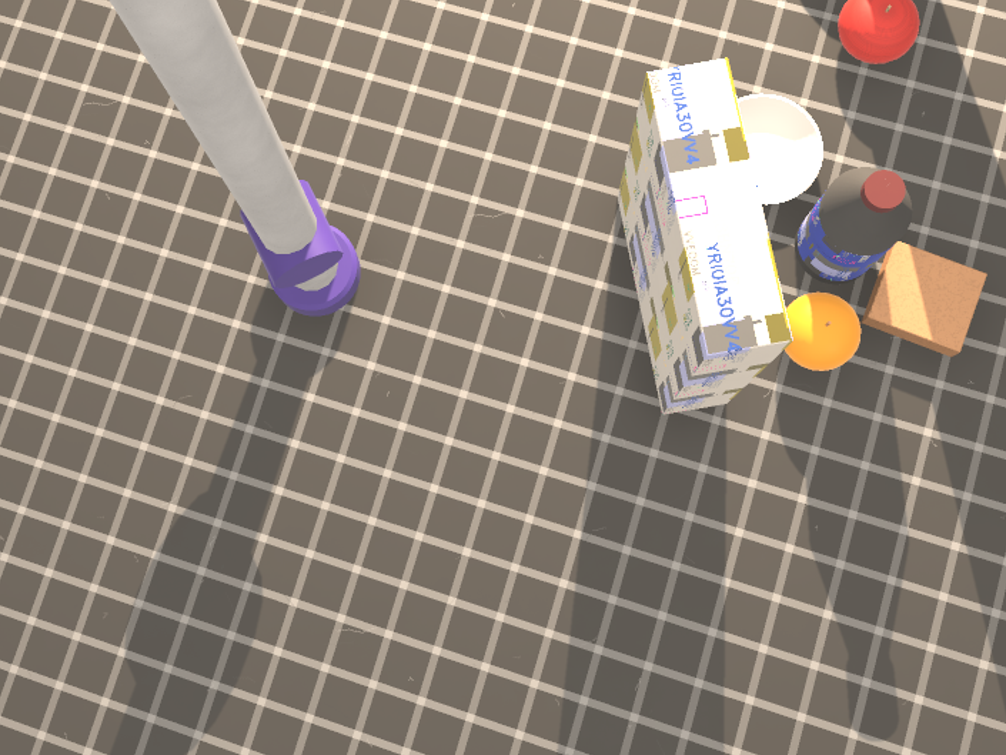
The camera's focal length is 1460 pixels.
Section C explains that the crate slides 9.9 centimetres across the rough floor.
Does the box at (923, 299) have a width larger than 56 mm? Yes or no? Yes
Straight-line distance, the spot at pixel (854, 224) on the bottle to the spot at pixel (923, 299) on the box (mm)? 149 mm
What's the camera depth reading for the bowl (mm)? 1289 mm
